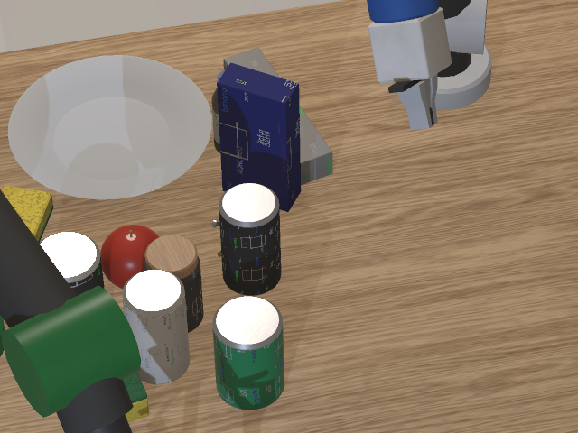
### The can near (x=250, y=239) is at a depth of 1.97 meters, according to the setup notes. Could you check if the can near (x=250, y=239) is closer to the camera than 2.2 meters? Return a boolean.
True

